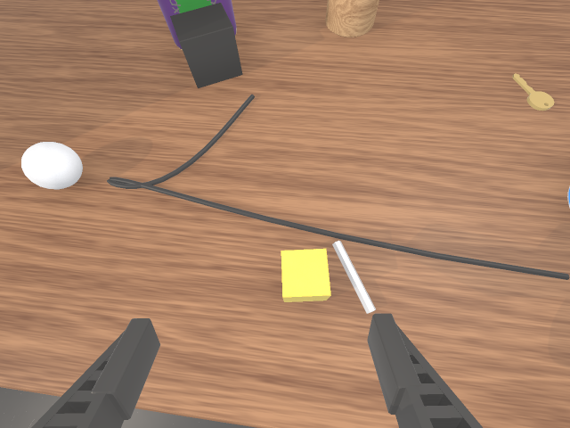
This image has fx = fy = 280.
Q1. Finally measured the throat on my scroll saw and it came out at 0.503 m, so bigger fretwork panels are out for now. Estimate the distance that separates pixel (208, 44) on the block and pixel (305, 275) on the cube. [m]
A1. 0.228 m

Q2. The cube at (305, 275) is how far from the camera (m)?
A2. 0.18 m

